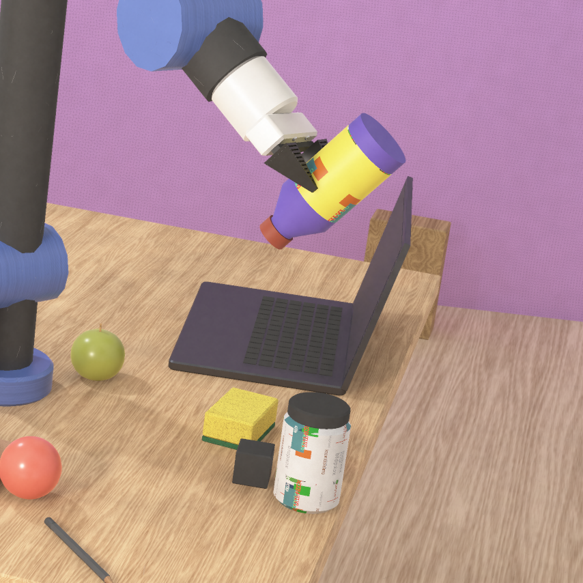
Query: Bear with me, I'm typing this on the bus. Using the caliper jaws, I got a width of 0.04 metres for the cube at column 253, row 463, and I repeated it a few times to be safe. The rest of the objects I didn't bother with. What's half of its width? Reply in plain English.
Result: It works out to 0.02 metres.
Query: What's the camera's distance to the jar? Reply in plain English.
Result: Depth: 1.72 metres.
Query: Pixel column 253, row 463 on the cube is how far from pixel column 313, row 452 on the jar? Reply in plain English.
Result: I get 0.09 metres.
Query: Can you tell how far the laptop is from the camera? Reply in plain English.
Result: The depth is 2.27 metres.
